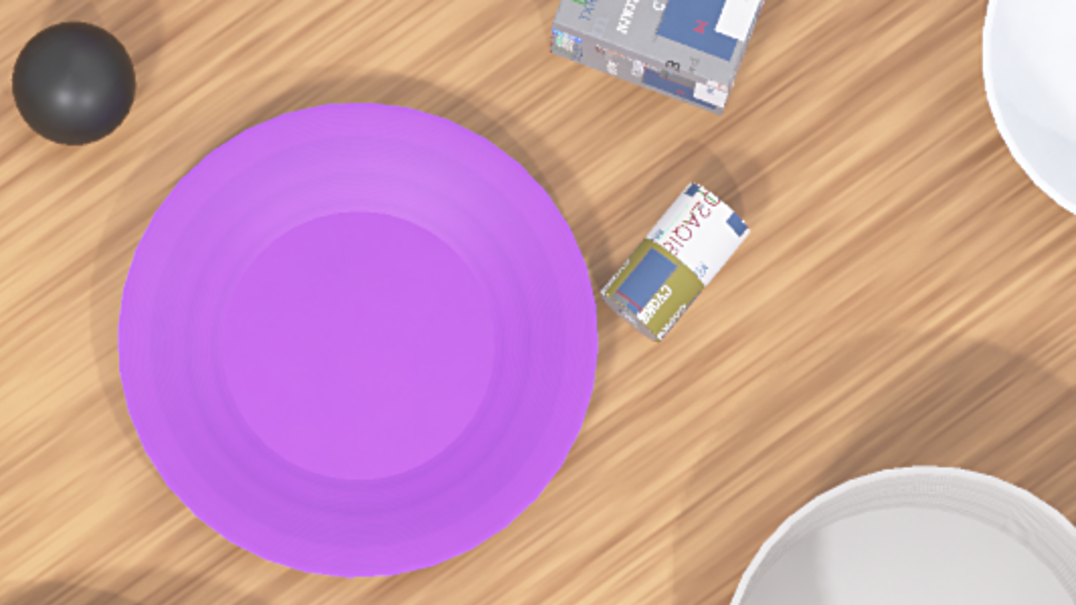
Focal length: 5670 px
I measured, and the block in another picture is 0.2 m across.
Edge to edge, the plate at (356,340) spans 0.2 m.
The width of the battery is 0.03 m.
